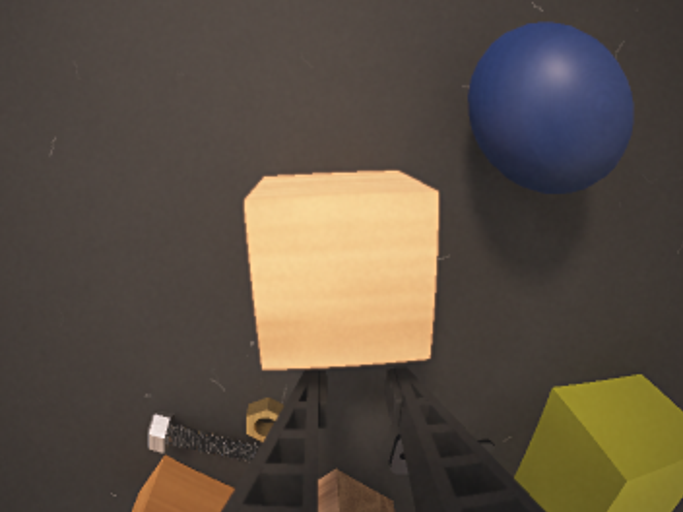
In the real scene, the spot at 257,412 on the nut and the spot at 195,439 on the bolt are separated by 2.4 centimeters, point to point.
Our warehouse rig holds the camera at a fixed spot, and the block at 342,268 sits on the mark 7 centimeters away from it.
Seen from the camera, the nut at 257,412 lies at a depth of 11 centimeters.
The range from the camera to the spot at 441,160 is 9.8 centimeters.
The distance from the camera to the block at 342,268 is 7 centimeters.
